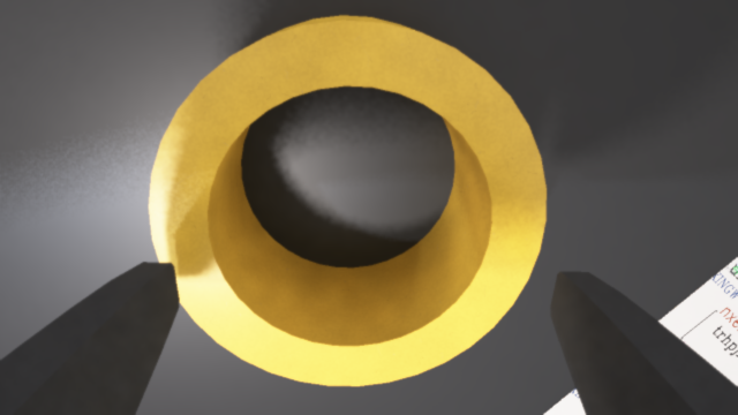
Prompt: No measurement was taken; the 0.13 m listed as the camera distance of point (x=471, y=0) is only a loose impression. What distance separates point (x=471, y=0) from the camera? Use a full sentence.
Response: Seen from the camera, point (x=471, y=0) lies at a depth of 0.161 m.

